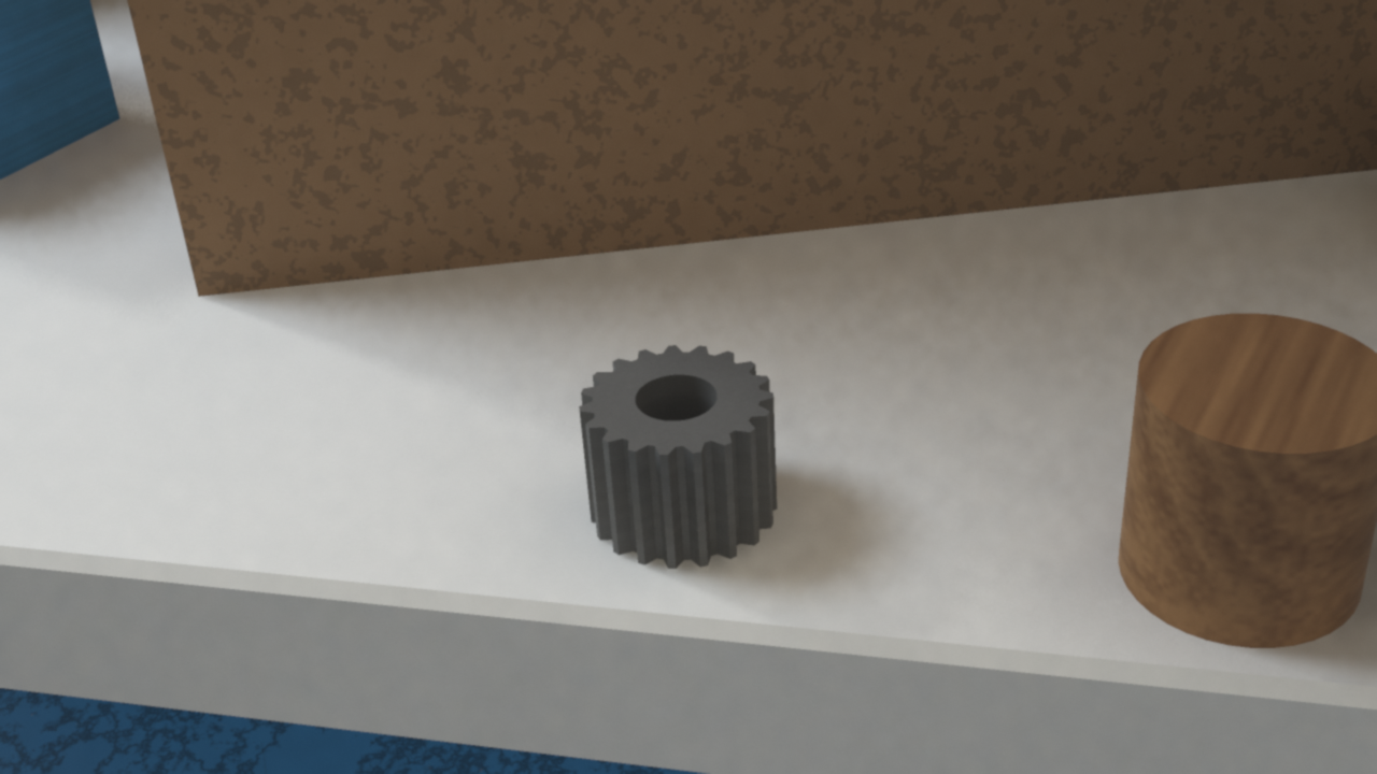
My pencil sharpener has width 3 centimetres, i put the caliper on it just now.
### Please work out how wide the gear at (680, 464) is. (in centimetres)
~3 centimetres

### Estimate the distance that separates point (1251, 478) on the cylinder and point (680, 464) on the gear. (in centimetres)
~7 centimetres

